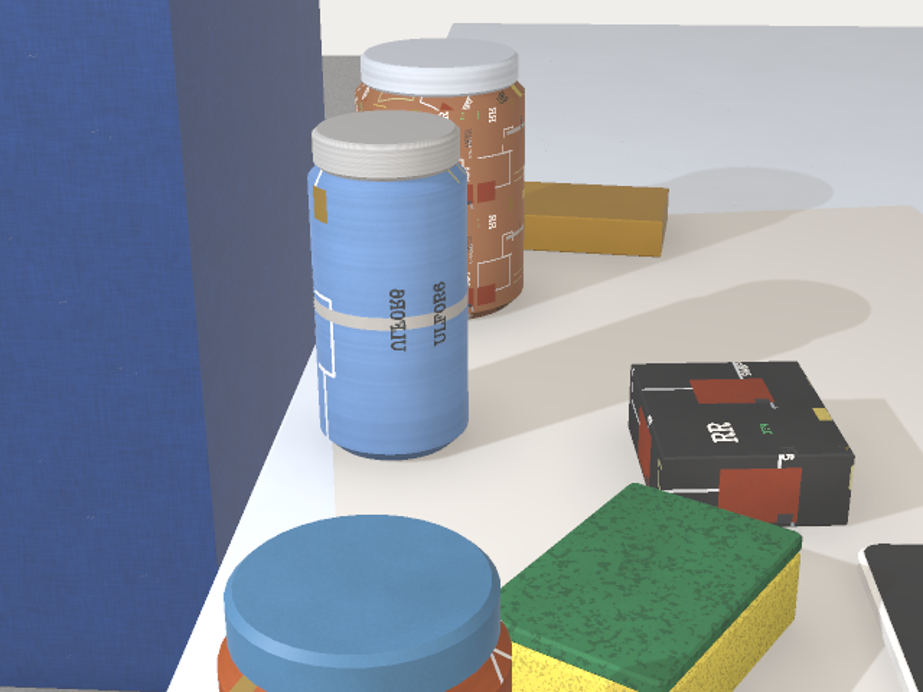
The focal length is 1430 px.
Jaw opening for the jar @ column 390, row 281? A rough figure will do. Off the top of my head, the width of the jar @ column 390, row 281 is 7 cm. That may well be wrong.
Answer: roughly 6 cm
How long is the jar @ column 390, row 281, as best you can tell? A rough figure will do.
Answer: roughly 15 cm
